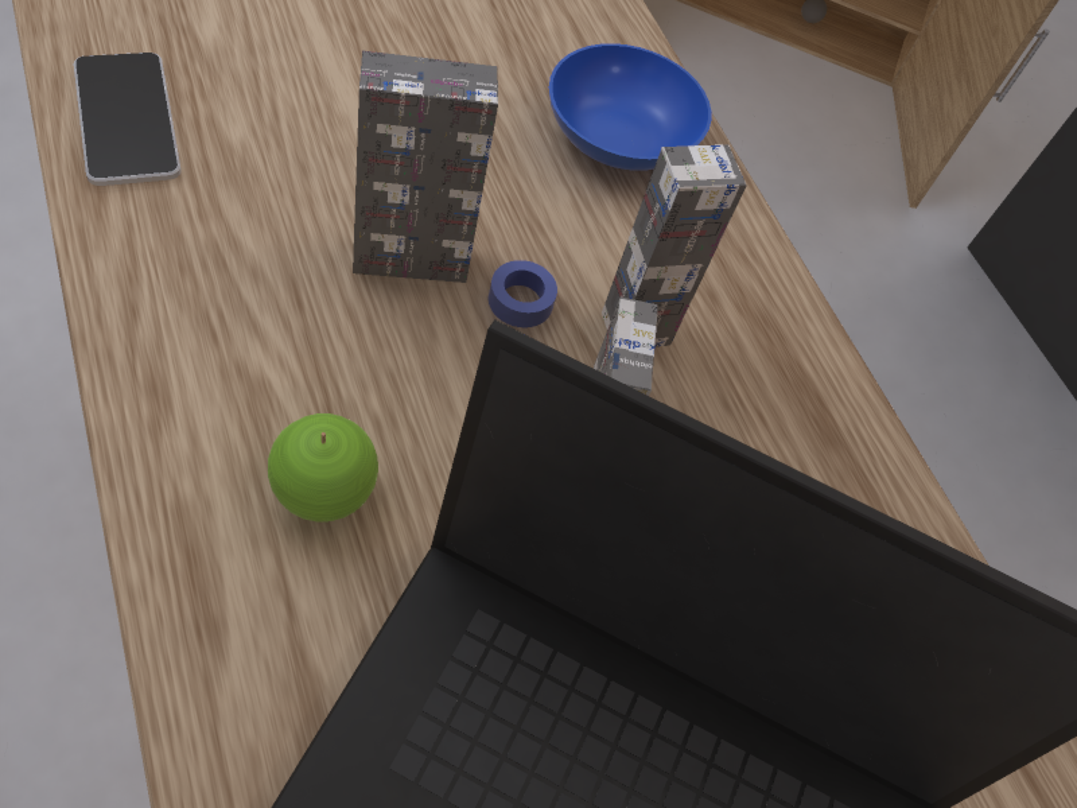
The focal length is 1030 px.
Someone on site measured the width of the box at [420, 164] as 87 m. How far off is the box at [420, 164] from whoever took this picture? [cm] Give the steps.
87 m can't be right, so I'll go by the picture.
Real size ≈ 8.7 cm
Edges: (357, 162), (484, 172)
Size in the image = √((484 − 357)² + (172 − 162)²) = 127 px
Depth = focal length × real size ÷ size in the image = 1030 × 8.7 ÷ 127 = 70.6 cm
